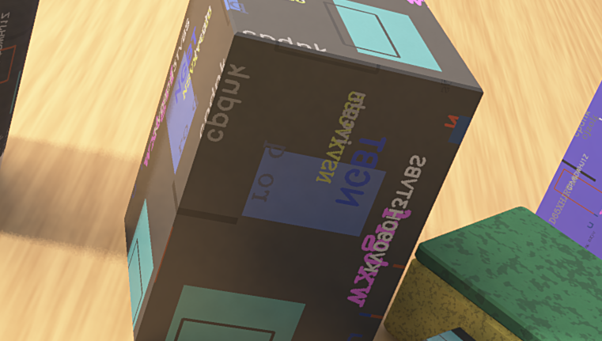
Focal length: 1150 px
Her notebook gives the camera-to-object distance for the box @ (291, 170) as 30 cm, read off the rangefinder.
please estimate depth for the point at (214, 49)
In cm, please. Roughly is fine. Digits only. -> 29
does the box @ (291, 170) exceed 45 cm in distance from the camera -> No.
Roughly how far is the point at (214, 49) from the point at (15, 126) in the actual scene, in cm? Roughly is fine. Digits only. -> 14
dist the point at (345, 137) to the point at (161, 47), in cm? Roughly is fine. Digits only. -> 22
